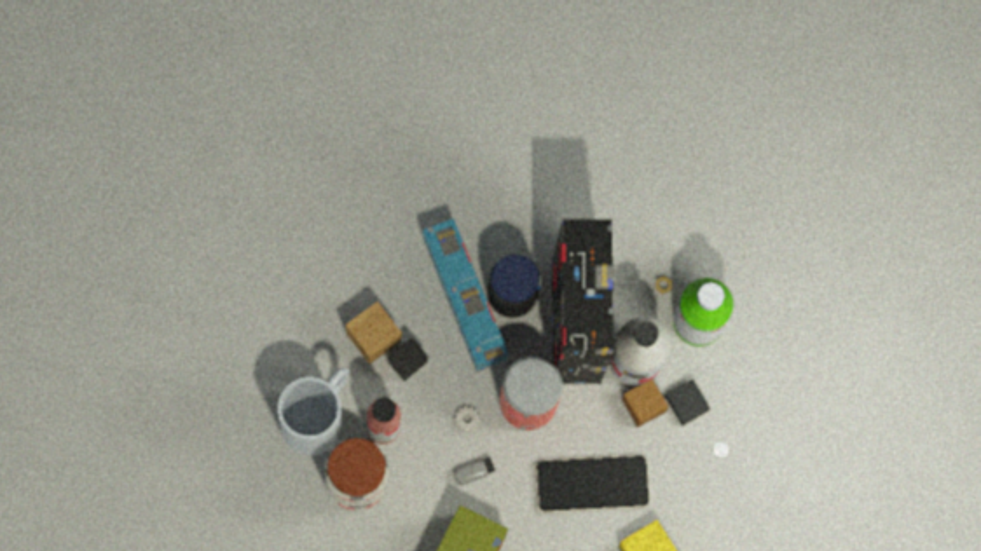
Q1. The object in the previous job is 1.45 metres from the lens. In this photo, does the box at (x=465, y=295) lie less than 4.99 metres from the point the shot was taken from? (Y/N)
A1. Y

